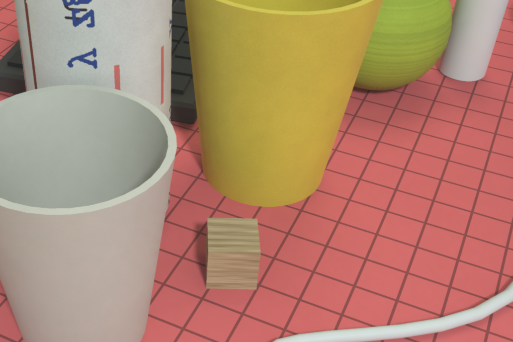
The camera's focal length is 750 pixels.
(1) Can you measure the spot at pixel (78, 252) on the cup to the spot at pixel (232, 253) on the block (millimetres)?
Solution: 94 mm
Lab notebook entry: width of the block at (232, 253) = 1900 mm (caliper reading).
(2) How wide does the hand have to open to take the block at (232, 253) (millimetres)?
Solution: I think there's been a mix-up: it looks like 23 mm, not 1900 mm.
